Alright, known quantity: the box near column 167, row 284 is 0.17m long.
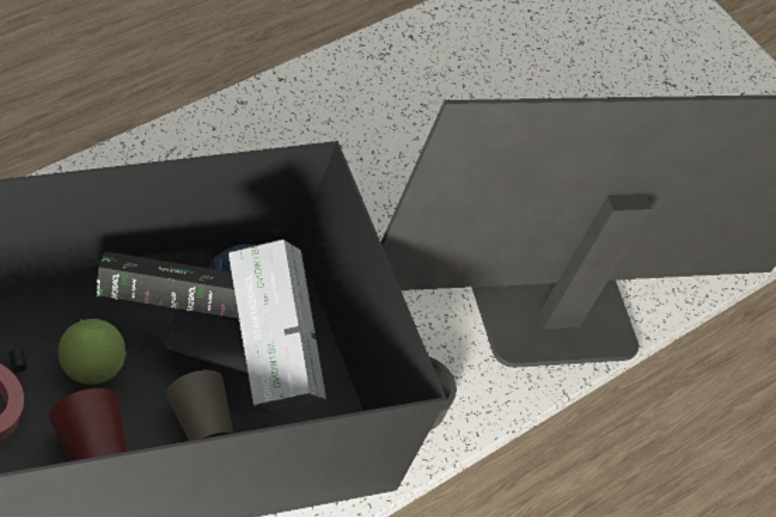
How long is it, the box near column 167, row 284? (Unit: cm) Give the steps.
Physical size = 17.0 cm (as stated)
Answer: 17.0 cm
